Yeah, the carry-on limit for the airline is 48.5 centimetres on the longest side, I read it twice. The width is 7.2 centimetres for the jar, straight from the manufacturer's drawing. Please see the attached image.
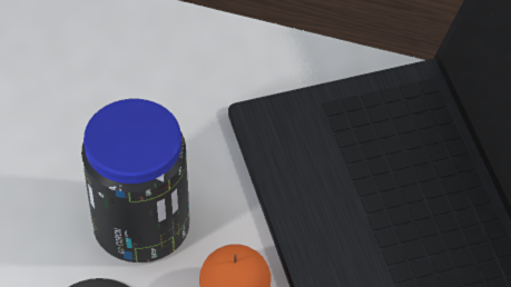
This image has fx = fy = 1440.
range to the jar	99.8 centimetres
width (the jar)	7.2 centimetres
